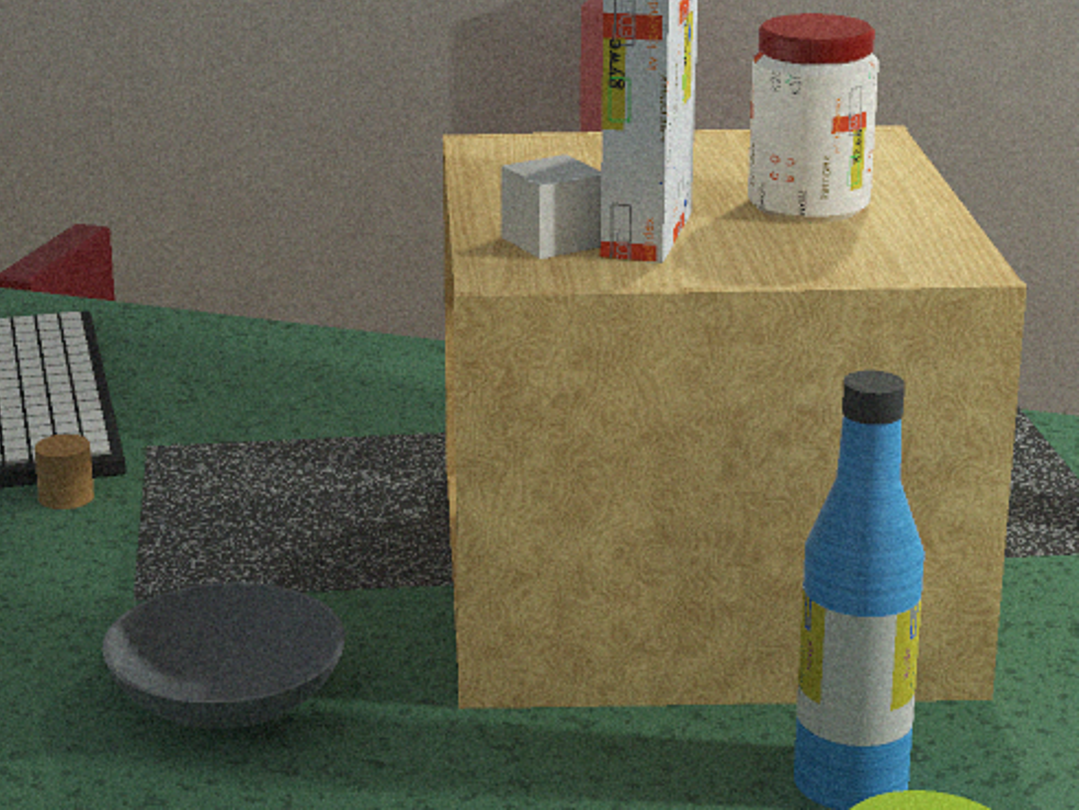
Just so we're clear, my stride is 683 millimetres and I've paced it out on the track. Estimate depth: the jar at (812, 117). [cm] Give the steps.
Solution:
True size ≈ 6.9 cm
Edge pixels: (750, 115), (873, 119)
Apparent size = sqrt((873 - 750)^2 + (119 - 115)^2) = 123 px
Focal length ≈ 2230 px
Distance = focal length * true size / apparent size = 2230 * 6.9 / 123 = 125.1 cm
